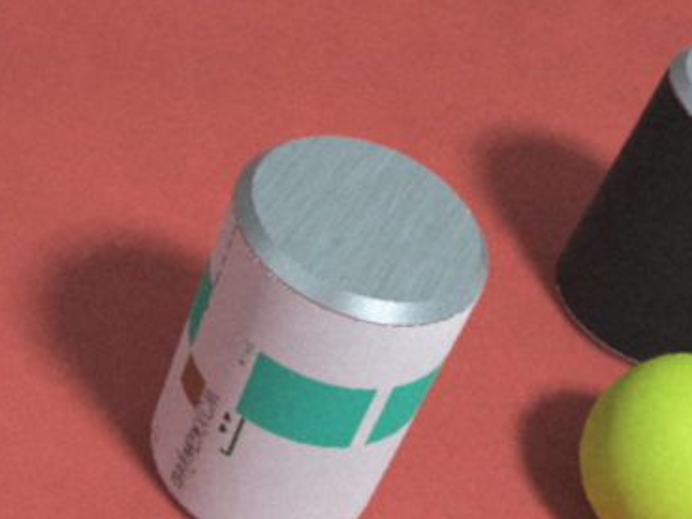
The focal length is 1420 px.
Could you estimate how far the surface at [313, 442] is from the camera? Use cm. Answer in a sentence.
The camera is separated from the surface at [313, 442] by 39.8 centimetres.

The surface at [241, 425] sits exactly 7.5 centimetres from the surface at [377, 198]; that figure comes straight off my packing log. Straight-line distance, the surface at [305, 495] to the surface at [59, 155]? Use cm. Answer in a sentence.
From the surface at [305, 495] to the surface at [59, 155] it is 19 centimetres.

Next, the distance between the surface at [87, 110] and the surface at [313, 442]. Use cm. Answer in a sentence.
In the real scene, the surface at [87, 110] and the surface at [313, 442] are separated by 21.8 centimetres, point to point.

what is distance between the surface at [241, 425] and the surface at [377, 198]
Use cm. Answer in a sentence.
As the crow flies, the surface at [241, 425] to the surface at [377, 198] is 7.5 centimetres.

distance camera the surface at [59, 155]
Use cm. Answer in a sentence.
Measured from the camera, the surface at [59, 155] is 53.9 centimetres away.

